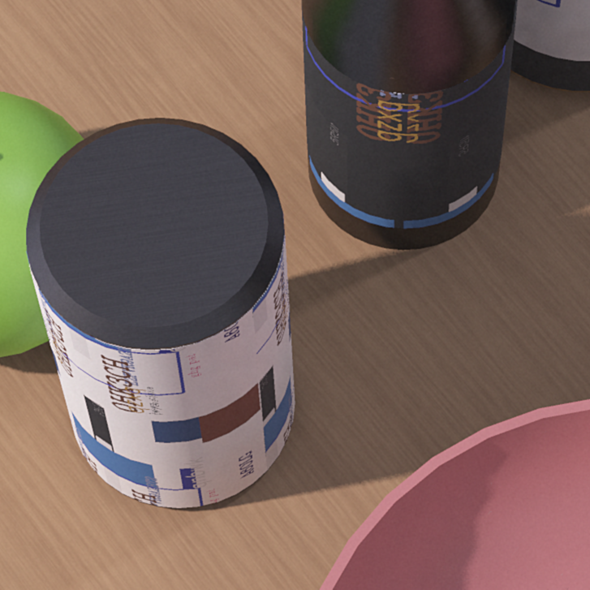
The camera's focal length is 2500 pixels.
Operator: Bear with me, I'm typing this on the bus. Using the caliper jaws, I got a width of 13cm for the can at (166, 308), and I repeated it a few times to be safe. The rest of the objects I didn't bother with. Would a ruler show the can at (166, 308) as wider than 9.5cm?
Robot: Yes
